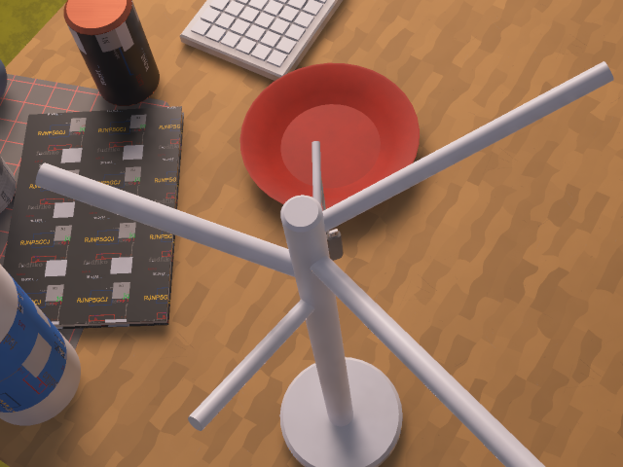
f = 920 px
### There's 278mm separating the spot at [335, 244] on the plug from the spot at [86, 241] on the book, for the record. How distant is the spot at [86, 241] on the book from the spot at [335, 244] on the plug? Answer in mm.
278

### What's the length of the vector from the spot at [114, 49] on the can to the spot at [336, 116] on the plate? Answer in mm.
227

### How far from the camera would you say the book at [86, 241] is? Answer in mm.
879

